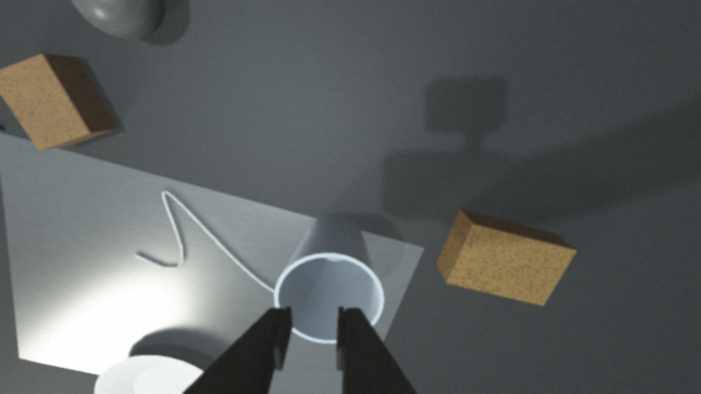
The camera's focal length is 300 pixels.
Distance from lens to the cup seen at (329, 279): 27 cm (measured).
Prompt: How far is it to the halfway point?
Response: 13.5 cm

